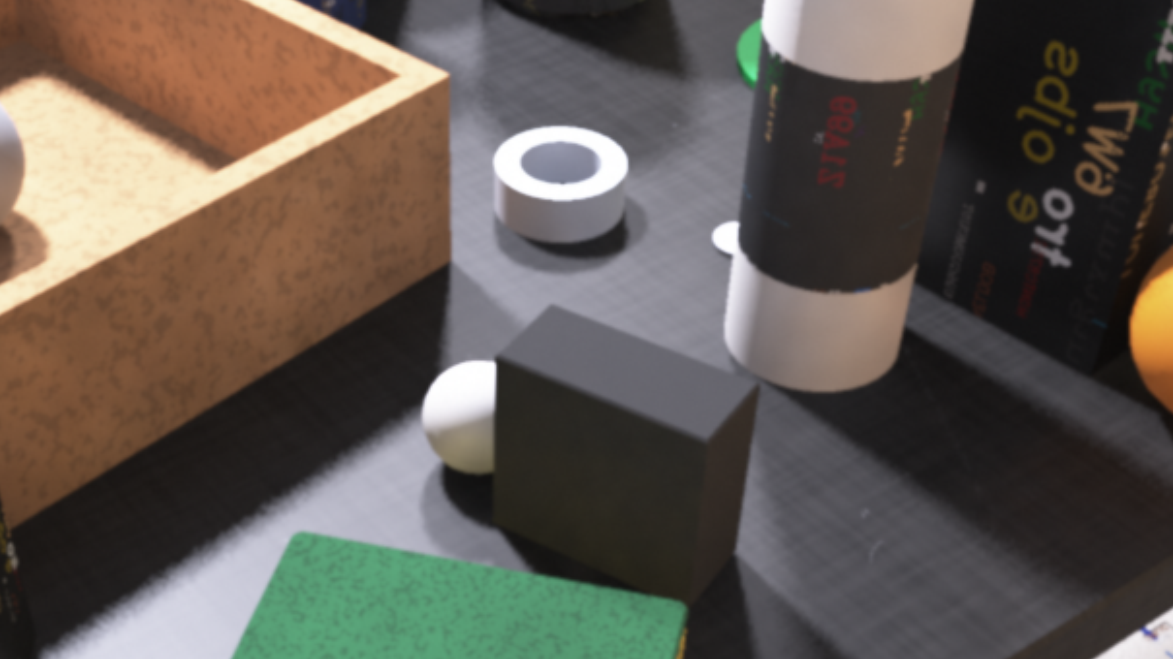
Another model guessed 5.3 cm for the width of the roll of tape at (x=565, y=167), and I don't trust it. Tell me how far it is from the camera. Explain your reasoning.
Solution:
True span ≈ 4.8 cm
Edges: (495, 185), (625, 185)
Span in pixels = 625 - 495 = 130 px
Focal length ≈ 1740 px
Depth = focal length * true span / span in pixels = 1740 * 4.8 / 130 = 64.2 cm
